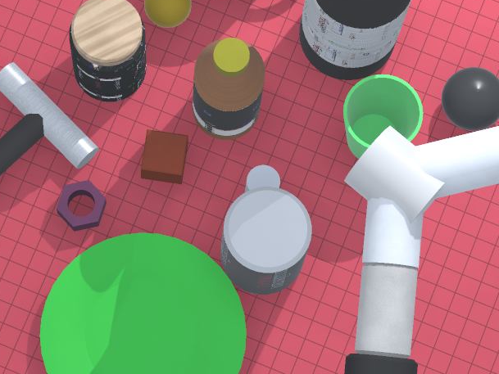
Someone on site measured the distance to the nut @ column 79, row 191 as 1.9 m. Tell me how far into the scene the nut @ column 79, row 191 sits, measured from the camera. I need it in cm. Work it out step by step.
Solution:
Distance = 190.0 cm, as given
Answer: 190.0 cm
